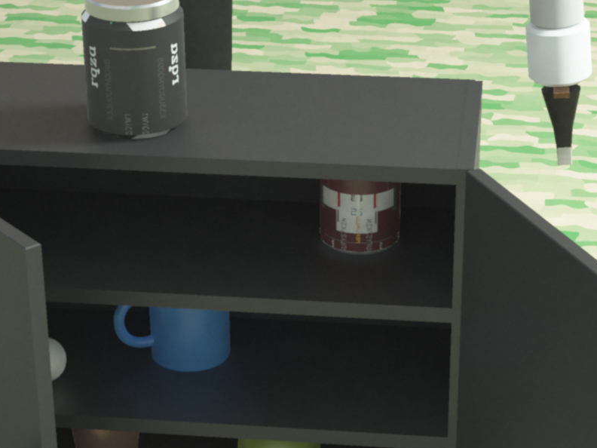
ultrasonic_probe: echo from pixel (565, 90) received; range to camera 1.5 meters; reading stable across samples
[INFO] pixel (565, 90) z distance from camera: 1.5 meters
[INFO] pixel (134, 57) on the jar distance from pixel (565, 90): 0.4 meters
